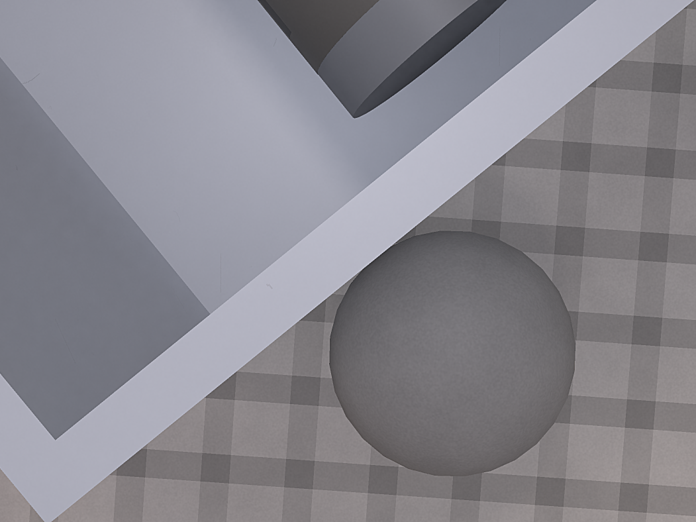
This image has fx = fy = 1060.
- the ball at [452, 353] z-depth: 10 in
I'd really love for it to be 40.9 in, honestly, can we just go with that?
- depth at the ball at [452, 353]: 10 in
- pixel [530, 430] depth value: 10.5 in
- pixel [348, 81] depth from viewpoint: 10.6 in
